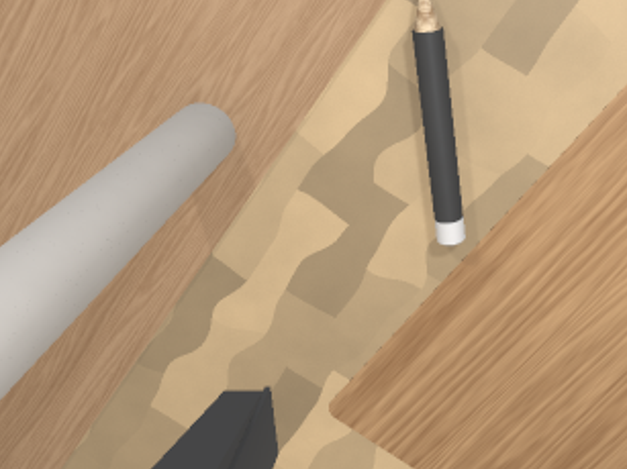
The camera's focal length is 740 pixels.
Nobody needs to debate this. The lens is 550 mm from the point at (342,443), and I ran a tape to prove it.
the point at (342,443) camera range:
550 mm
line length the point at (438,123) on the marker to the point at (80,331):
1296 mm
